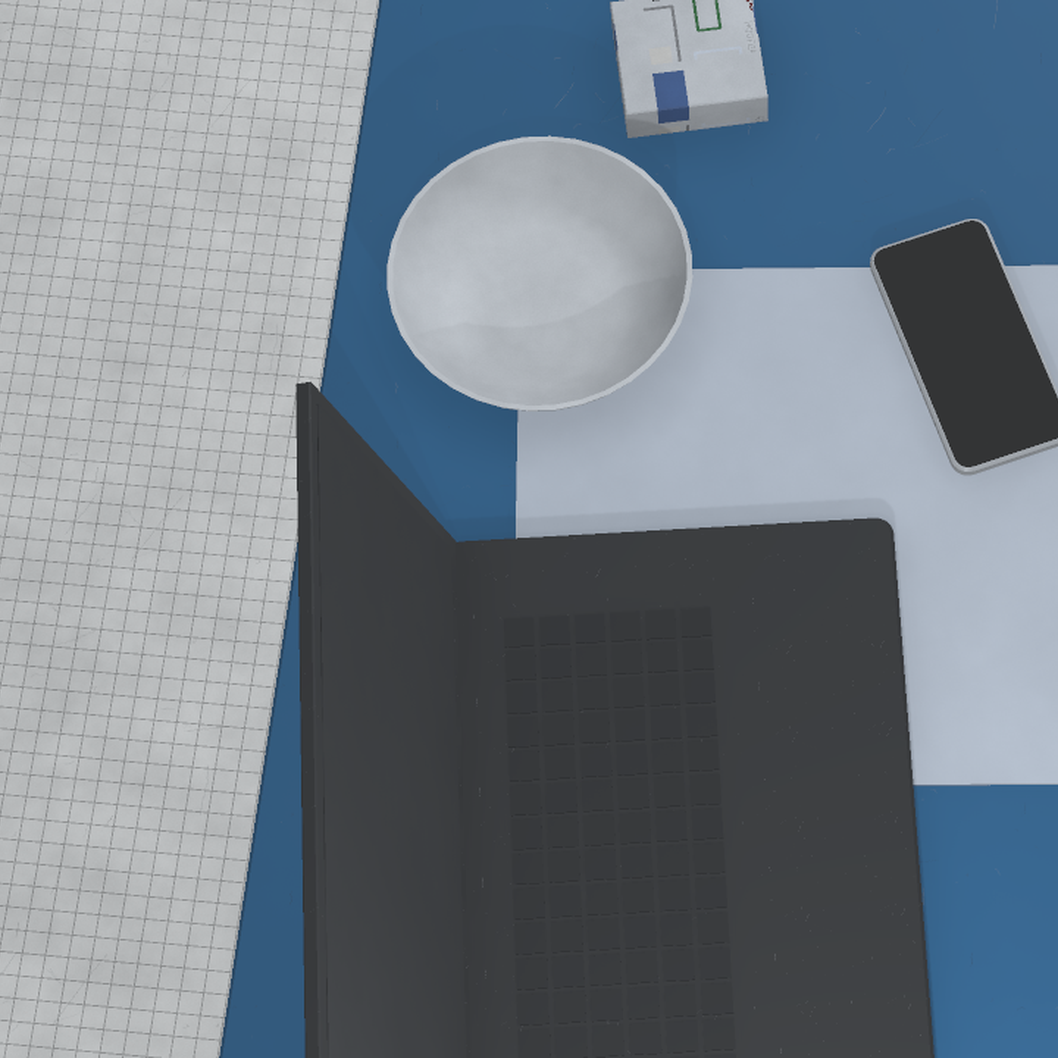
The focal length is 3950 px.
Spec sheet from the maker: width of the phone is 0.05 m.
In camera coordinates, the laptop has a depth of 1.5 m.
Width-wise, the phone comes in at 0.05 m.
